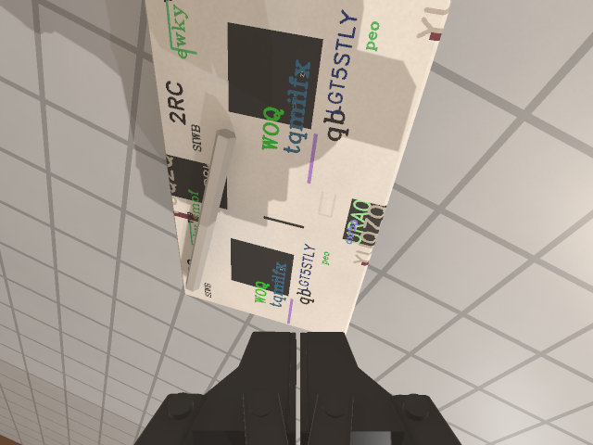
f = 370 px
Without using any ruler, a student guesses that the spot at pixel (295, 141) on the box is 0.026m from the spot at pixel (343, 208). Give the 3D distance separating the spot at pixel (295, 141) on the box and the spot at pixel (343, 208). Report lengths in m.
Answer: 0.022
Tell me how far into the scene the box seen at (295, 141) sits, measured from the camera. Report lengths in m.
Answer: 0.092
